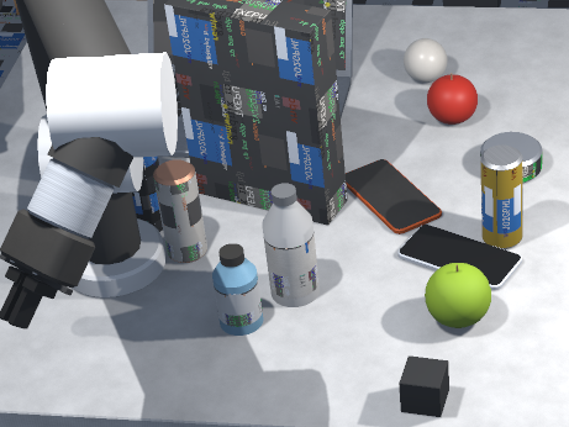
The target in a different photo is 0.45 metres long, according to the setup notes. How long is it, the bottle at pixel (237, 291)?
about 0.12 metres
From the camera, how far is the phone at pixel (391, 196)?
about 2.16 metres
